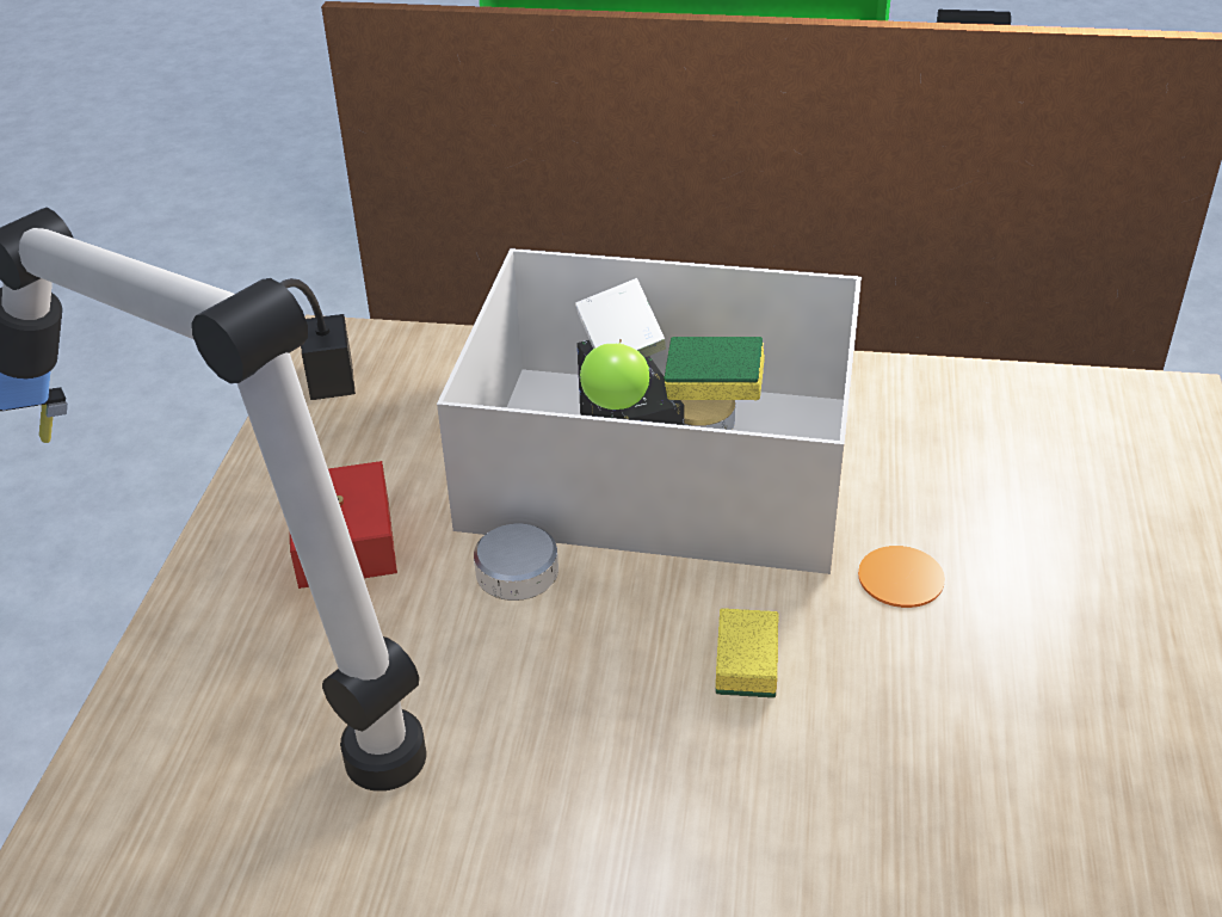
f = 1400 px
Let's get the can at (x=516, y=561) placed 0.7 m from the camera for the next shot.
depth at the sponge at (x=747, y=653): 1.3 m
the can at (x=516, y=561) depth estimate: 1.4 m
